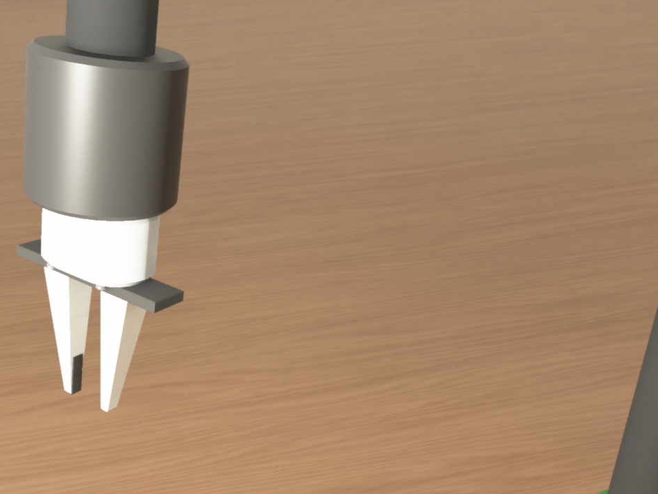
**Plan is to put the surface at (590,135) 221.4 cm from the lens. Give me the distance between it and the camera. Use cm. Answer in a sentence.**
The camera sees the surface at (590,135) at a depth of 166 cm.

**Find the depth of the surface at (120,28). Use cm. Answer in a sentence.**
The depth at the surface at (120,28) is 36.8 cm.

